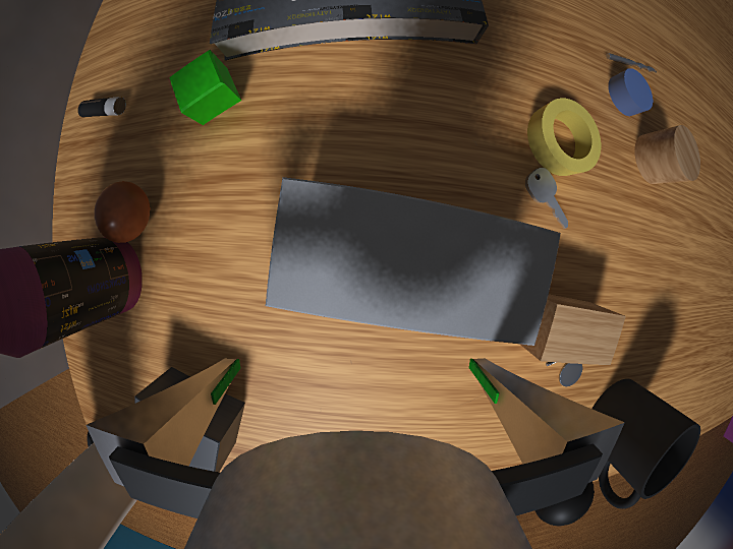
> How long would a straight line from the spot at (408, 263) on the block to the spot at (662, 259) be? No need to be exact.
About 24 centimetres, straight-line.
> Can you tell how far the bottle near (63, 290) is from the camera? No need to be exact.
Estimated at 11 centimetres.
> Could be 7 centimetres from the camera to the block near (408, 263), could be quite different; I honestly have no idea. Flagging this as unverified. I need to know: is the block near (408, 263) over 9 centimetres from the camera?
yes
